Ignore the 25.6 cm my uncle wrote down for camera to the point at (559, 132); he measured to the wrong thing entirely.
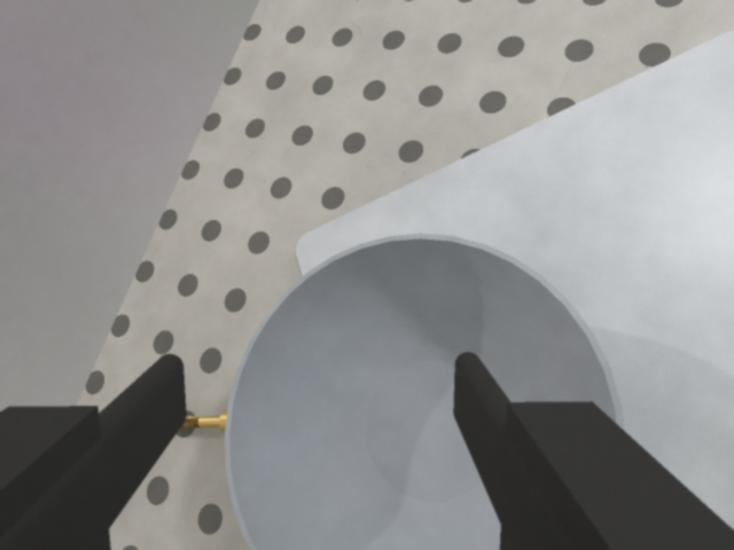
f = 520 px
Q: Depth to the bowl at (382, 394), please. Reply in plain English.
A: 32.1 cm, roughly.
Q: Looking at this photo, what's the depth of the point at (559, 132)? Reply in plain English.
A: The point at (559, 132) sits about 34.1 cm away.
